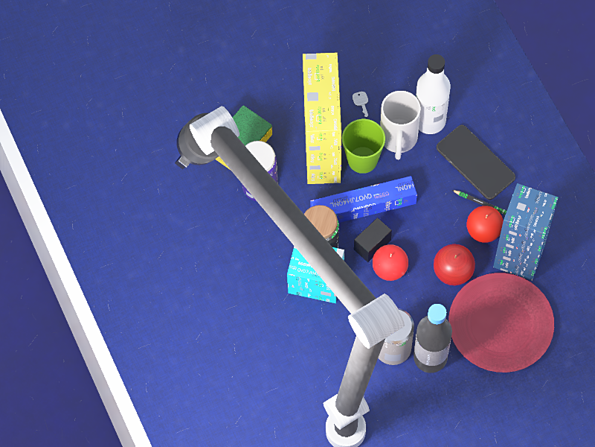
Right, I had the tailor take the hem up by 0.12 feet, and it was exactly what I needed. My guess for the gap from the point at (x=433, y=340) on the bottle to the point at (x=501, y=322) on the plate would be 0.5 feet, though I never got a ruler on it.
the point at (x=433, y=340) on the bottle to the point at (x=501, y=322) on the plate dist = 0.7 feet
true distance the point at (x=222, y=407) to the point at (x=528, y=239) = 2 feet
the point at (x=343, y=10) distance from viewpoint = 11.5 feet
